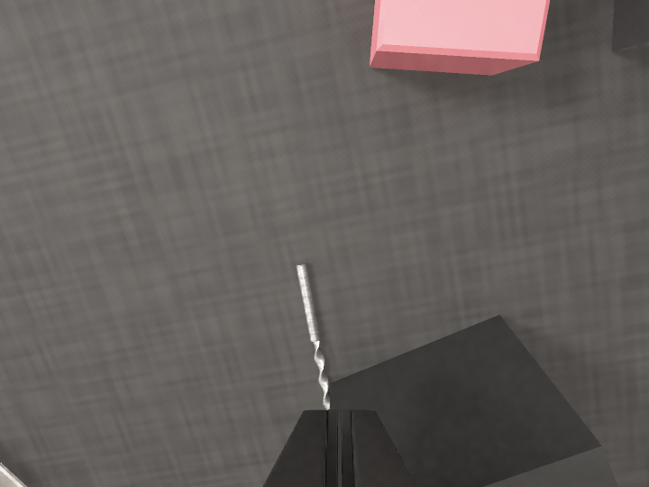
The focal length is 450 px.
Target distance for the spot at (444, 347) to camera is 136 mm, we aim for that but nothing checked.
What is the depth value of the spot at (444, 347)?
139 mm
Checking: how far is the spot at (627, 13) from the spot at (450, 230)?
69 mm
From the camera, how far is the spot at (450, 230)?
135 mm
